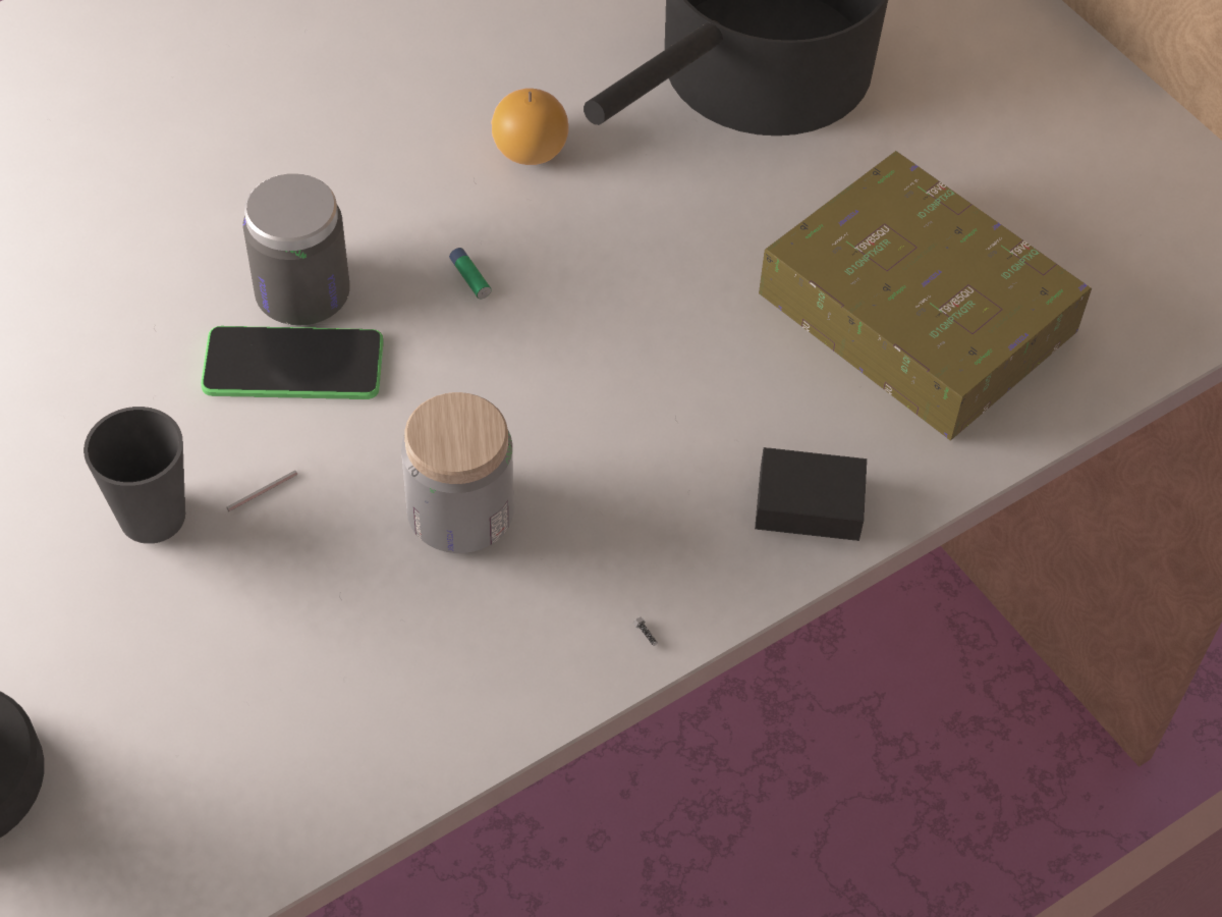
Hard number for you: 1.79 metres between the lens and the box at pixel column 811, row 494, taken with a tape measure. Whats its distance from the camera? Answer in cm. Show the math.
Distance from the camera ≈ 179.0 cm (given)
So the depth is 179.0 cm.
